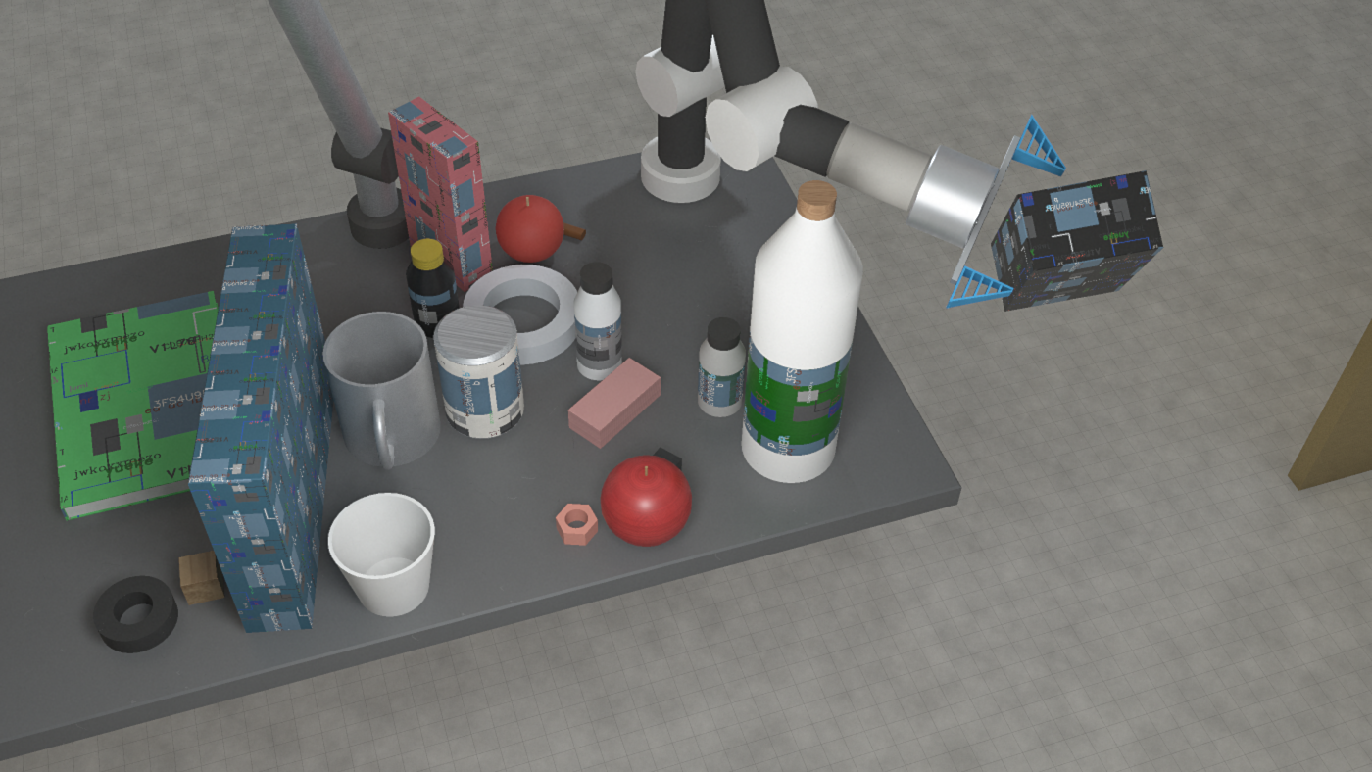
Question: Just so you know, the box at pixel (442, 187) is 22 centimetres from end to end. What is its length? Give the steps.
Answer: True span = 22.0 cm (as stated)
Answer: 22.0 cm
